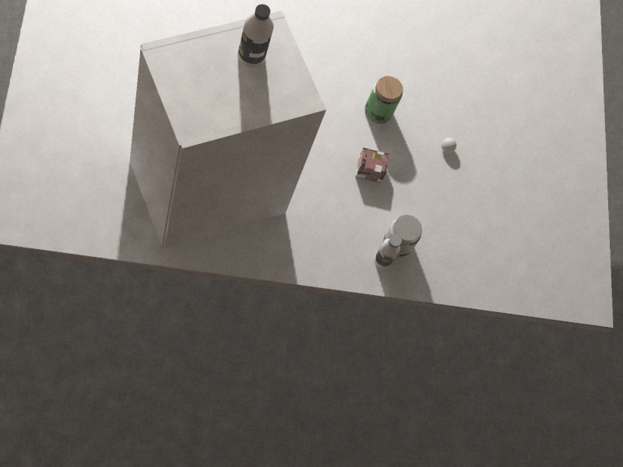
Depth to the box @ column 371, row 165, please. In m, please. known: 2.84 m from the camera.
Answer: 2.84 m
